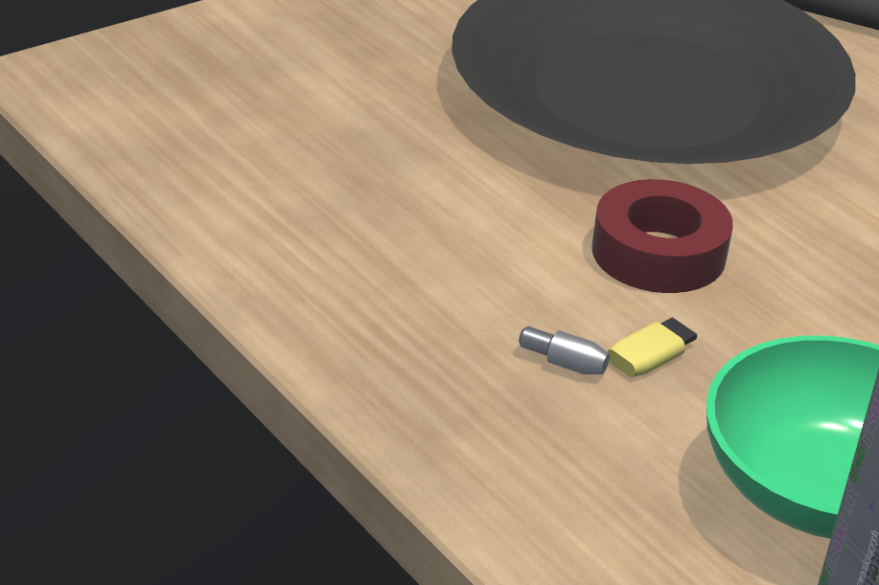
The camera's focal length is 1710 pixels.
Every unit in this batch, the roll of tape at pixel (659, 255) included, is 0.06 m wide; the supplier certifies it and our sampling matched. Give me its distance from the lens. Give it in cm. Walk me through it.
Physical size: about 6.0 cm (from the question)
Edge pixels: (594, 223), (727, 248)
Apparent size = sqrt((727 - 594)^2 + (248 - 223)^2) = 135 px
Depth = focal length * physical size / apparent size = 1710 * 6.0 / 135 = 76.0 cm
